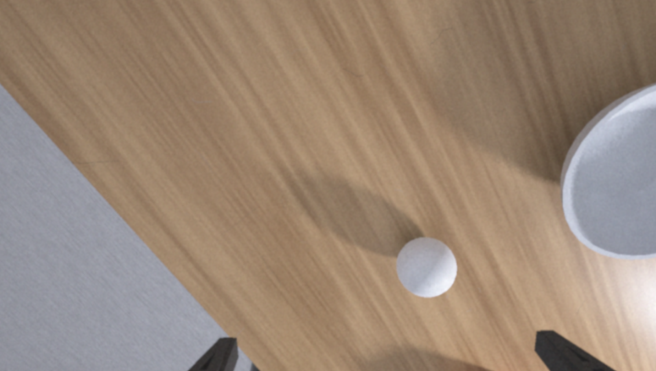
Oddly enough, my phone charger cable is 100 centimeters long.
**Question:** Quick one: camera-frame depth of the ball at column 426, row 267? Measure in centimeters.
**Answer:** Approx. 24.5 centimeters

